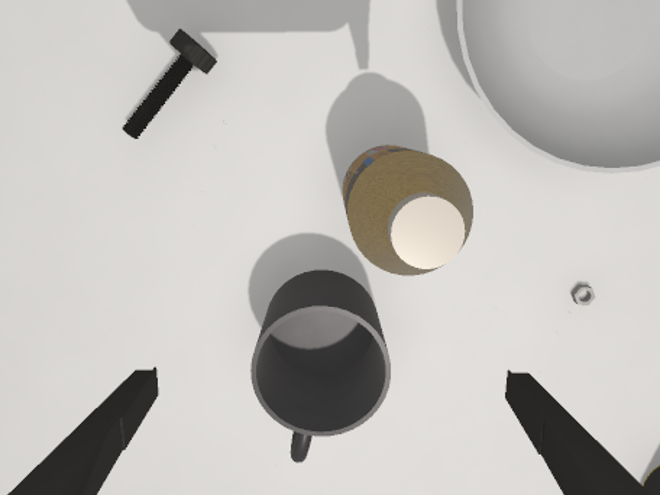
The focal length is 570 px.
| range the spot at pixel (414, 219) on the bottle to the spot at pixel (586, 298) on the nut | 227 mm. |
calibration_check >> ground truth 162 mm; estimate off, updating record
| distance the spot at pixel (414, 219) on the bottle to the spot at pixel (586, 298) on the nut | 162 mm. |
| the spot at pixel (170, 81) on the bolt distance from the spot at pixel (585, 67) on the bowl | 187 mm. |
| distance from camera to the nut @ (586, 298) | 285 mm. |
